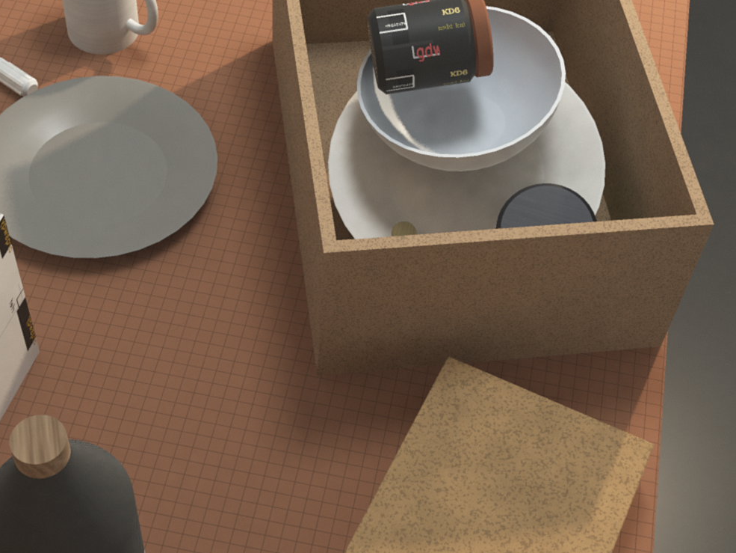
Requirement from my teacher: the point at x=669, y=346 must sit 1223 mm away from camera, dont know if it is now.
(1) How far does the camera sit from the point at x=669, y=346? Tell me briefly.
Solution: Relative to the camera, the point at x=669, y=346 sits at a depth of 2199 mm.
